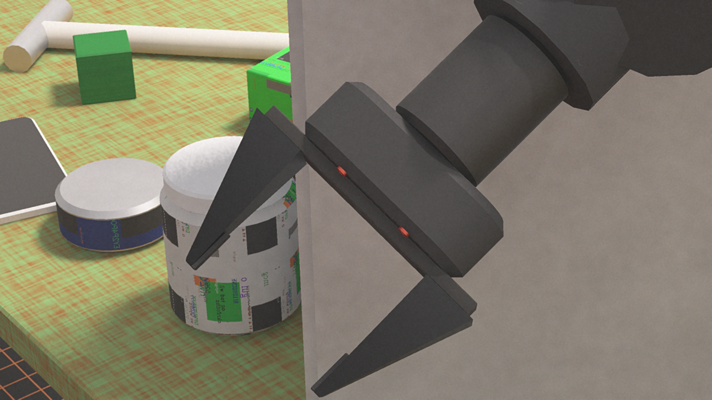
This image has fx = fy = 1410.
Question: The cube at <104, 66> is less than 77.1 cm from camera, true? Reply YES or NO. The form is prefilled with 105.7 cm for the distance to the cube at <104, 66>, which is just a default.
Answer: NO

